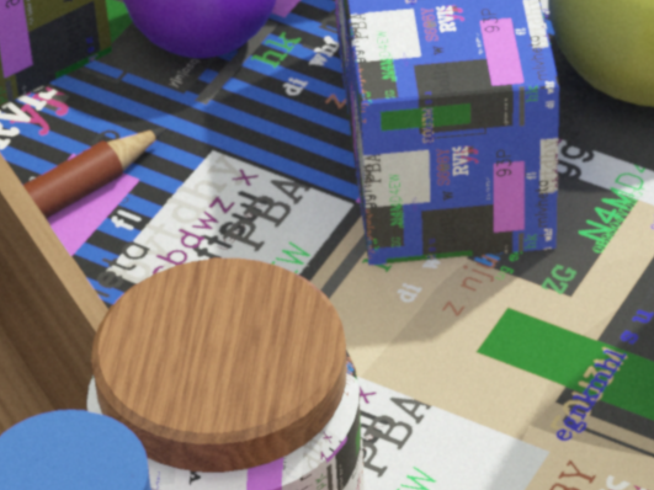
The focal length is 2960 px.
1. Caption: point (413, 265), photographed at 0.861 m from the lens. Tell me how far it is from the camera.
It's 0.861 m away.
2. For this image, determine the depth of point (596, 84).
Depth: 0.89 m.
